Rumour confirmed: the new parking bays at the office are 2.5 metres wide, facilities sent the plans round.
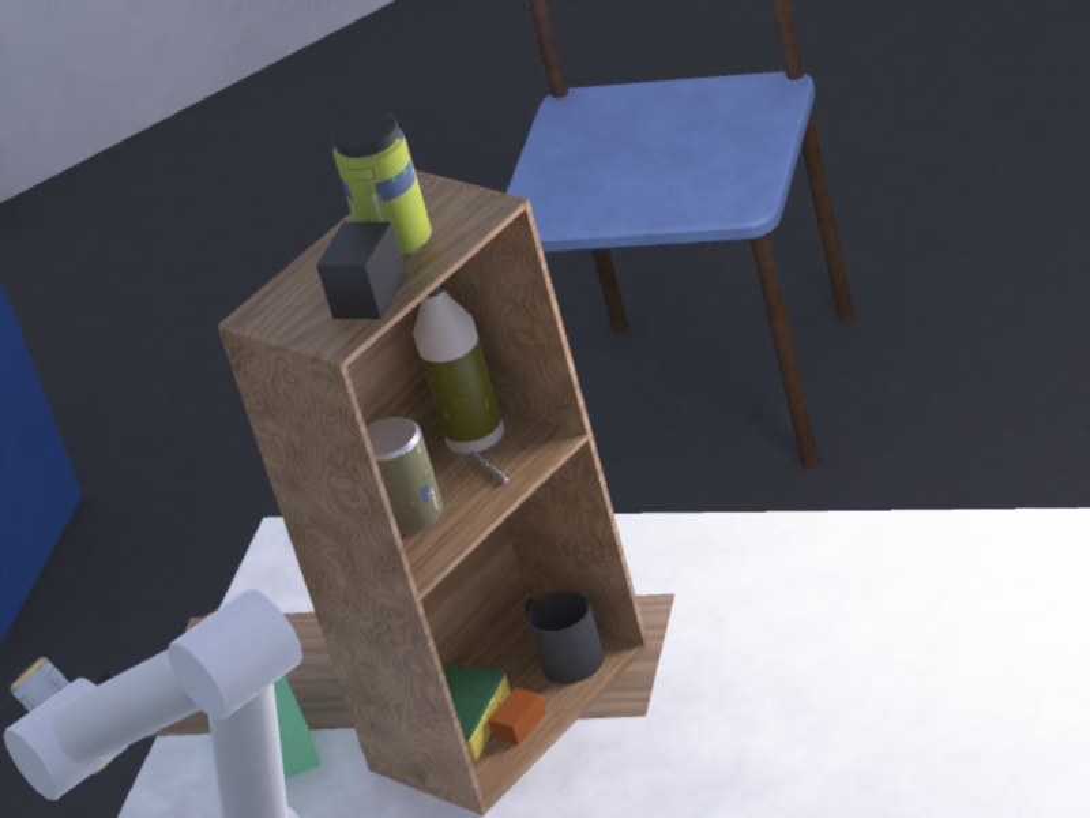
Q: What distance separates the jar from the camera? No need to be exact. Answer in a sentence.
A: Its depth is about 3.6 metres.
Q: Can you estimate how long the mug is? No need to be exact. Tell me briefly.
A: 0.1 metres or so.
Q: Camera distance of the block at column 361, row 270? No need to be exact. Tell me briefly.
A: Maybe 3.6 metres.
